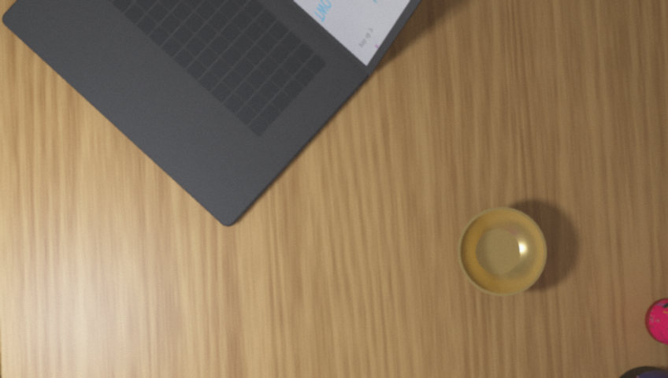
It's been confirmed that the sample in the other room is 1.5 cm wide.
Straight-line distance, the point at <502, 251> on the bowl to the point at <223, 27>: 40.1 cm.
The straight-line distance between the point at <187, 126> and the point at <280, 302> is 22.3 cm.
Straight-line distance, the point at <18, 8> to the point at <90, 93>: 12.8 cm.
